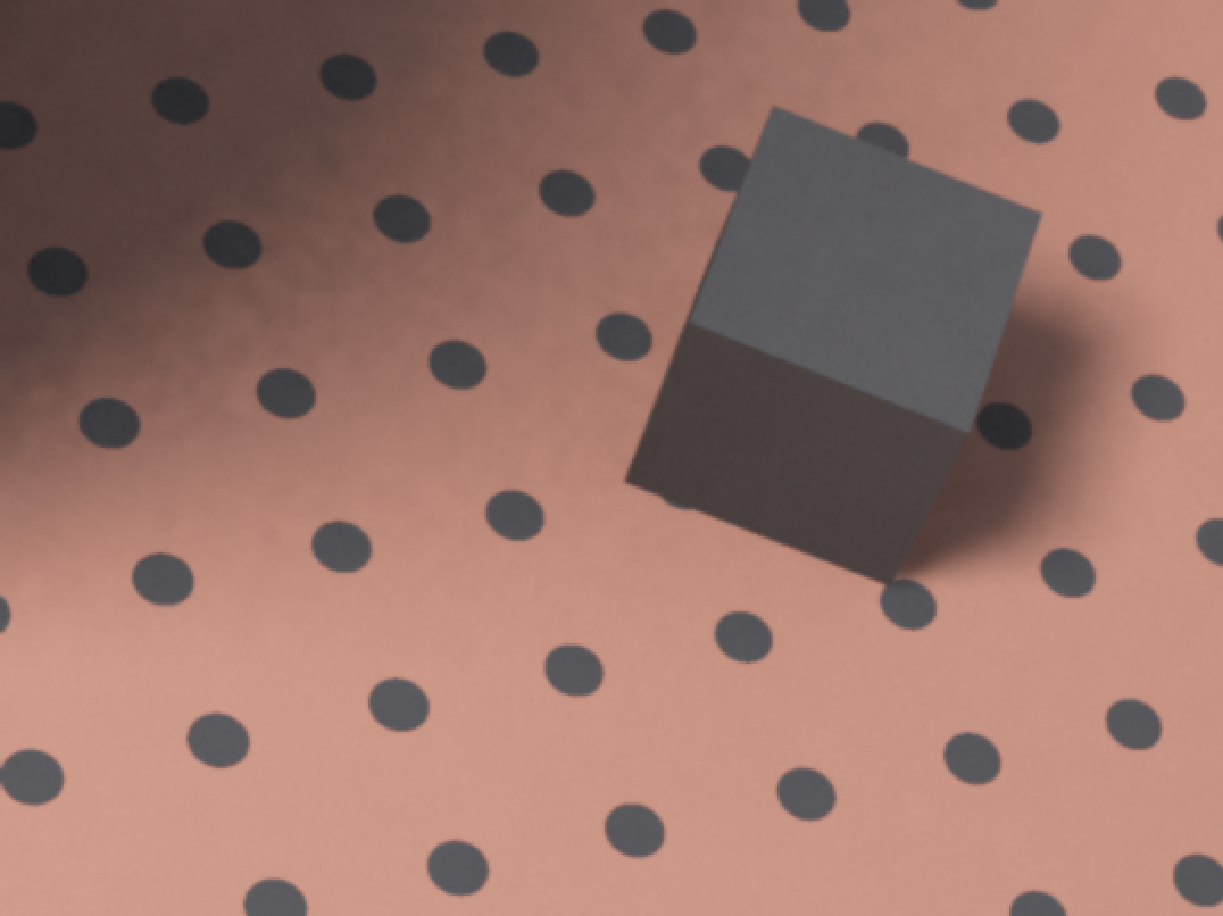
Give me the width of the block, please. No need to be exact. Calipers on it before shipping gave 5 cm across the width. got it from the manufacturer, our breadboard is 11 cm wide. 5 cm.
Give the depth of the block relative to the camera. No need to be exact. About 82 cm.
